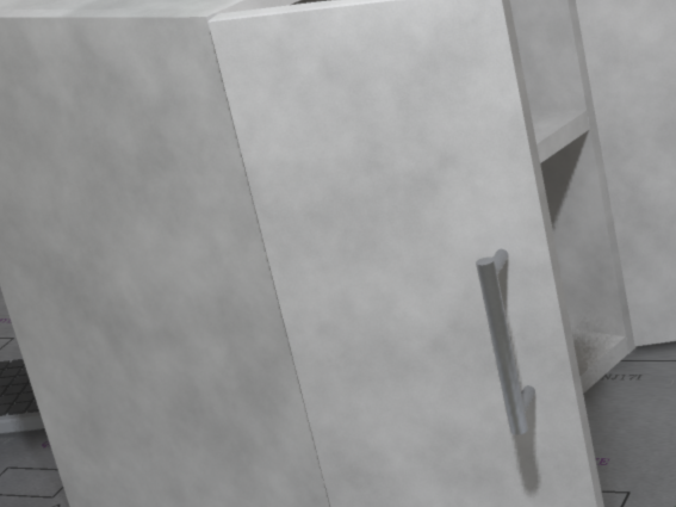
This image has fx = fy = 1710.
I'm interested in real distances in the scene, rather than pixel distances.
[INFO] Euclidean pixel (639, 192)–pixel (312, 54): 0.453 m
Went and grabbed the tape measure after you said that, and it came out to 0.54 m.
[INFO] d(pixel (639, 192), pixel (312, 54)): 0.54 m
